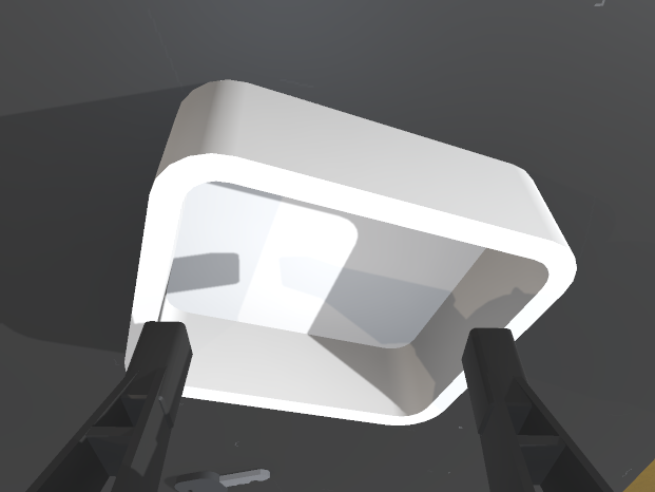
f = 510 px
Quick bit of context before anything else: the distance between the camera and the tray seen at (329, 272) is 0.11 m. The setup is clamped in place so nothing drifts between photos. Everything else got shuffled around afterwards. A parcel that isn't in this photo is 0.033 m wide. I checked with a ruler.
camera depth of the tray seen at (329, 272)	0.11 m
